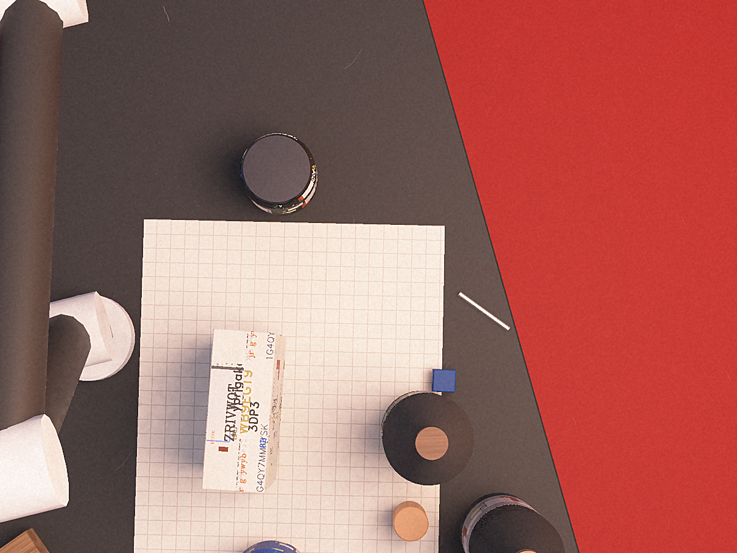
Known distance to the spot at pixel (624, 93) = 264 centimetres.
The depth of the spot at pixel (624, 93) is 264 centimetres.
